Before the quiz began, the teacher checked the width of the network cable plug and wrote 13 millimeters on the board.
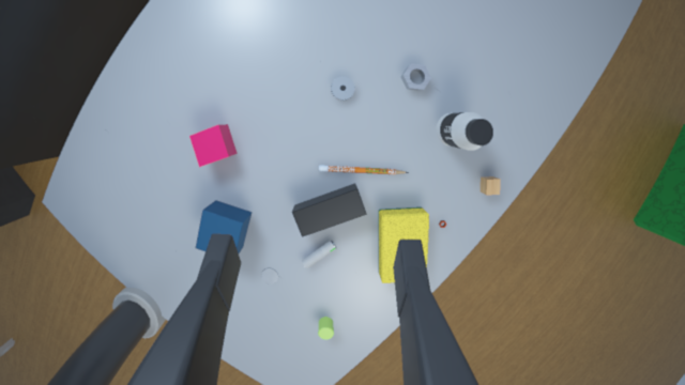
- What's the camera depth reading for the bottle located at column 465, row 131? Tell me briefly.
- Its depth is about 353 millimeters.
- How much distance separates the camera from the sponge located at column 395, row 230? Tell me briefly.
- Looks like 422 millimeters.
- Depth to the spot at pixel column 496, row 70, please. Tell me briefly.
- Looks like 417 millimeters.
